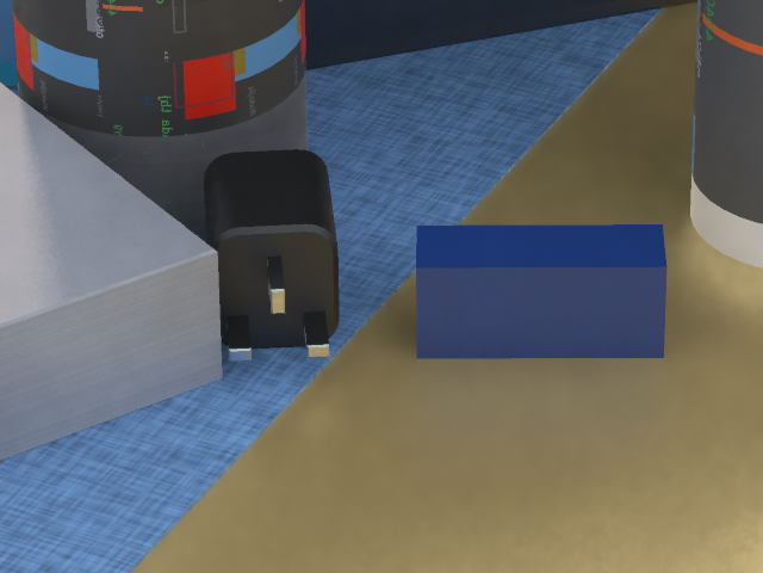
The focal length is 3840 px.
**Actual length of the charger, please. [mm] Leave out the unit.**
59

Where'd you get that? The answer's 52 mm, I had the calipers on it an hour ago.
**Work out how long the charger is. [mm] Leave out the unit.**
52

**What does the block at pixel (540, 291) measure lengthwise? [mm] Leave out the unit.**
62

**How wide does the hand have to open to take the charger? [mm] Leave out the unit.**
30

